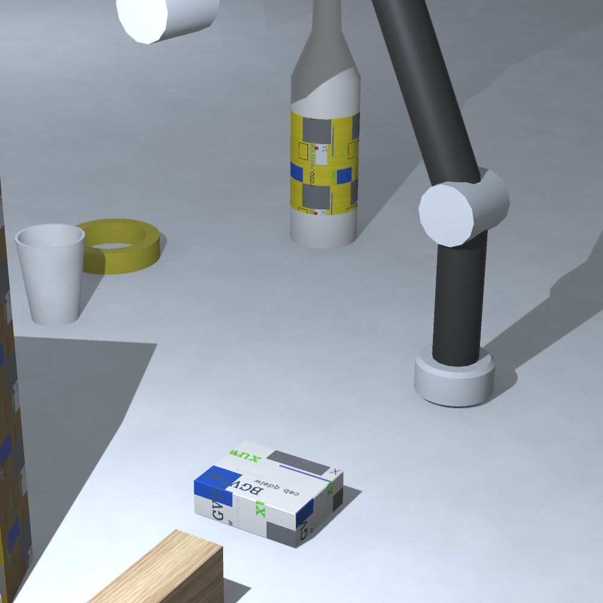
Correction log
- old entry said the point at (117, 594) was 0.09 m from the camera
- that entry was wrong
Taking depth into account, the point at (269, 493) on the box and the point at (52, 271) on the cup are 0.4 m apart.
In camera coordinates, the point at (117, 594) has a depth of 0.87 m.
